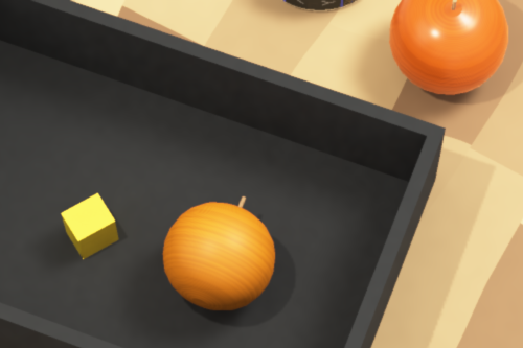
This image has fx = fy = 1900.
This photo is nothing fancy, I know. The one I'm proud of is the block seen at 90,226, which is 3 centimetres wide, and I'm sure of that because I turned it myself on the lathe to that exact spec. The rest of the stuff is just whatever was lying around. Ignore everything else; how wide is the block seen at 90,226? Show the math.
Real span ≈ 3.0 cm, as given
There's nothing to calculate: the width is 3.0 cm.
